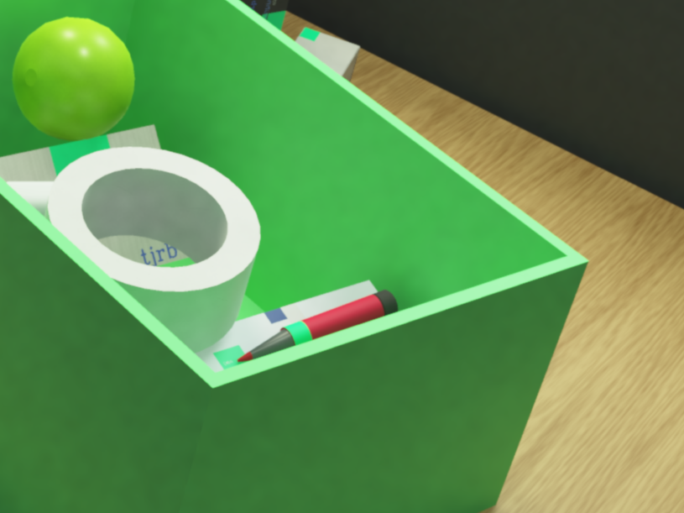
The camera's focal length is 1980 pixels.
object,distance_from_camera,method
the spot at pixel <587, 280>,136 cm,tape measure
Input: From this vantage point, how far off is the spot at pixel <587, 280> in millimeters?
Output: 1360 millimetres
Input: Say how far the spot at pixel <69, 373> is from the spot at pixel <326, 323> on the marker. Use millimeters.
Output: 165 millimetres
